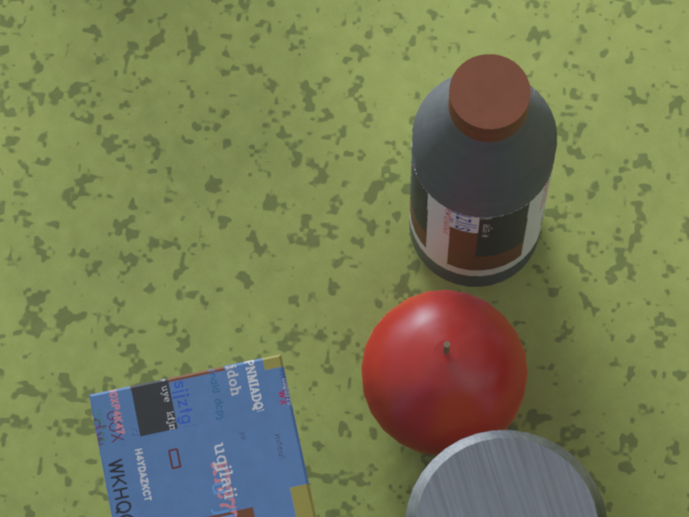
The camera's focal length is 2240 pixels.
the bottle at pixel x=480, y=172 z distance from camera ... 845mm.
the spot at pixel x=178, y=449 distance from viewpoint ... 633mm.
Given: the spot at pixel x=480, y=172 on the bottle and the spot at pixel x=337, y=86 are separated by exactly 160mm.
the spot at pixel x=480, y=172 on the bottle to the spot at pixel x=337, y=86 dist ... 160mm.
